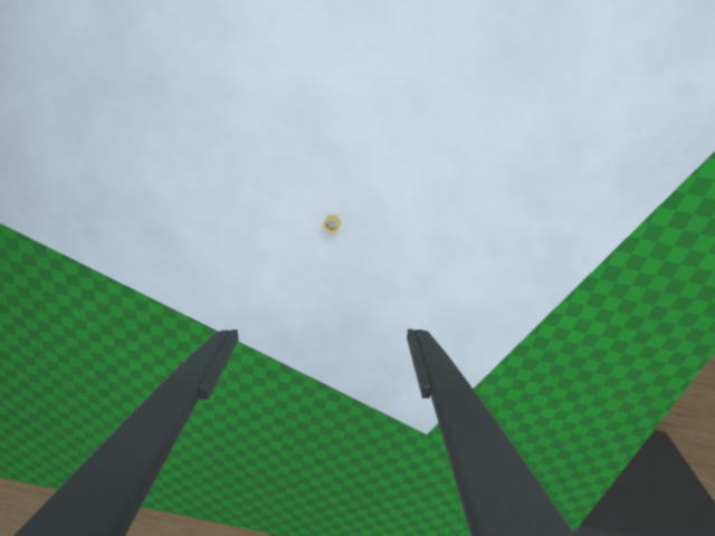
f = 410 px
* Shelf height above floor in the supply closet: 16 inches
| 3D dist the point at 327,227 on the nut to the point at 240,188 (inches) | 3 |
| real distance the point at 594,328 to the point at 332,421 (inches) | 10.6 |
